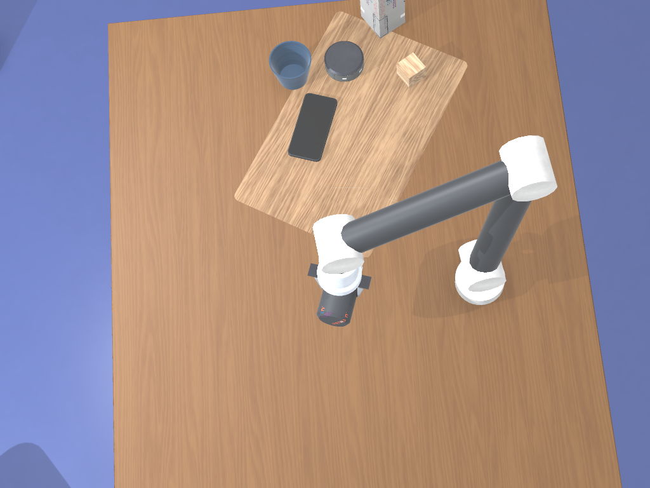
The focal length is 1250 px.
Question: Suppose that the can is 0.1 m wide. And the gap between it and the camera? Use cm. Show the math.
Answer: Real size ≈ 10.0 cm (from the question)
Endpoints: (324, 61), (364, 61)
Size in pixels = 364 - 324 = 40 px
Distance from the camera = focal length · real size / size in pixels = 1250 · 10.0 / 40 = 312.5 cm
